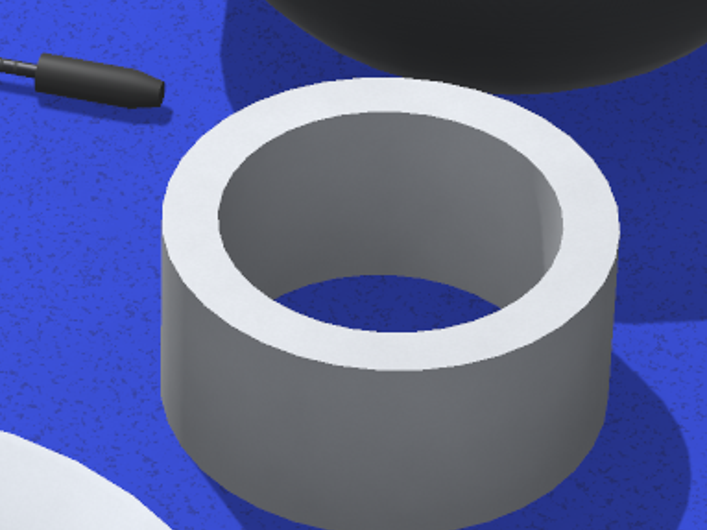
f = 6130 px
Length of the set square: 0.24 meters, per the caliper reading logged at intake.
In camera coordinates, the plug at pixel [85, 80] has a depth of 1.45 meters.
